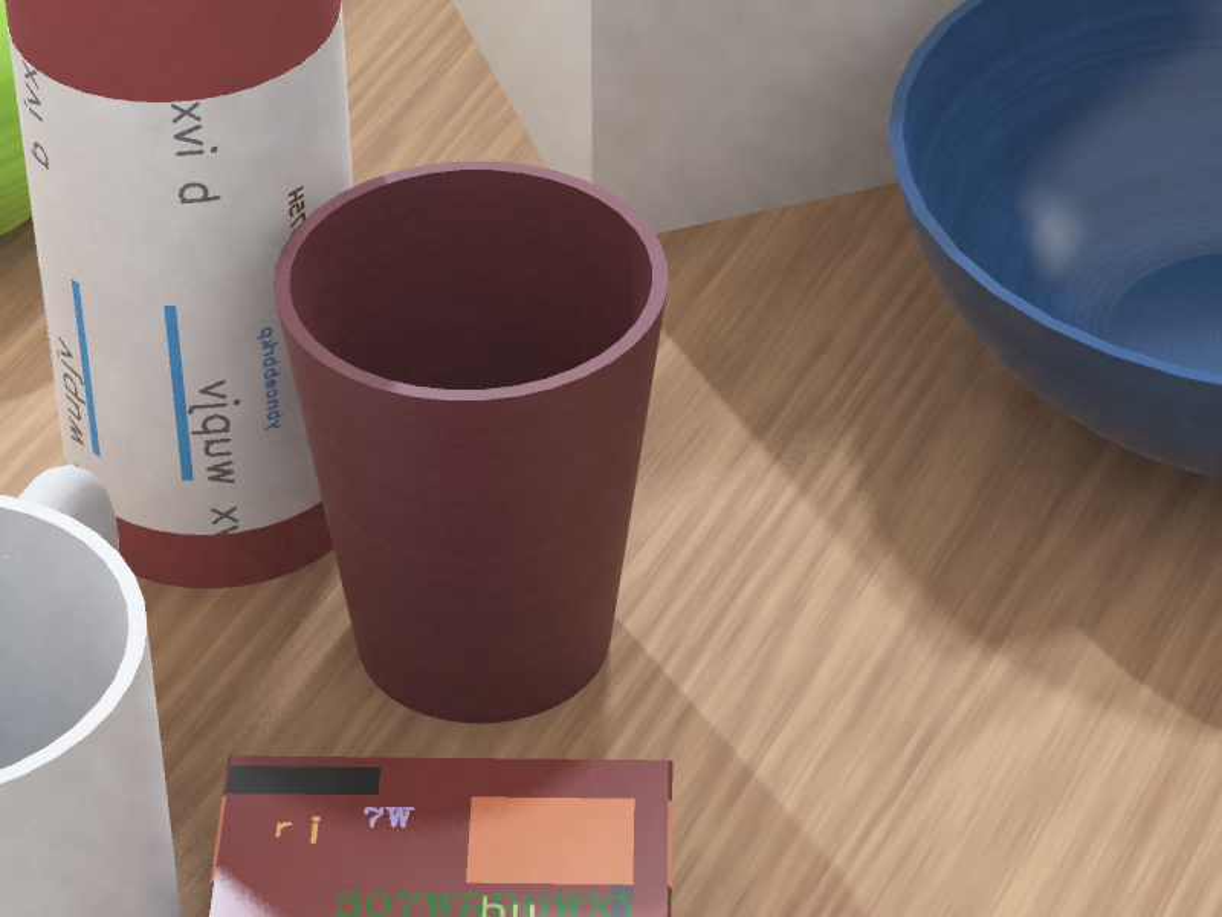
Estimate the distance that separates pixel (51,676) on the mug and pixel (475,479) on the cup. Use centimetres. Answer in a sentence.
The straight-line distance between pixel (51,676) on the mug and pixel (475,479) on the cup is 8.7 centimeters.

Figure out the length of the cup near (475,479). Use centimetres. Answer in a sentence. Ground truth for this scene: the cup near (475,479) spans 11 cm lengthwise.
The longest visible dimension of the cup near (475,479) is 11 centimeters.

